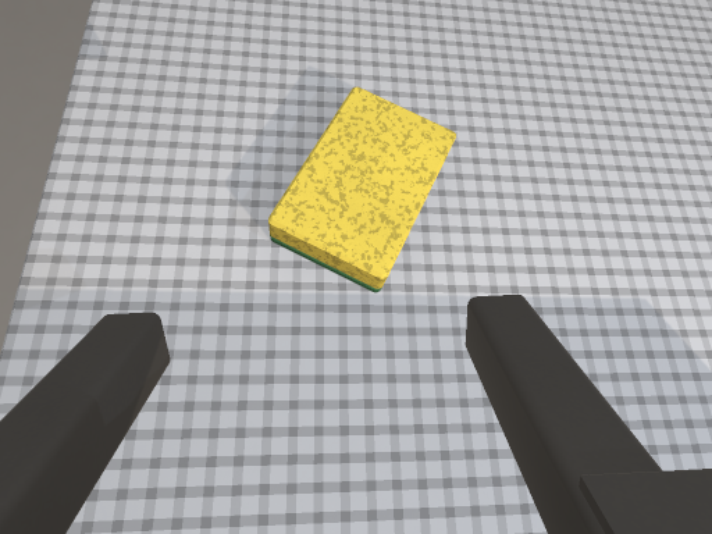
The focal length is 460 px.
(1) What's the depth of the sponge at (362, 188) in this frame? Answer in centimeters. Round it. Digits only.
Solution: 27
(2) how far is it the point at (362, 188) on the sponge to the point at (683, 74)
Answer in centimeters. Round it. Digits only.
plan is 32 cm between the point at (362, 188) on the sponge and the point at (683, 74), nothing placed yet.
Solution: 30
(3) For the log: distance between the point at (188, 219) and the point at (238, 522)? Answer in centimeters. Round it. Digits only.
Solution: 17
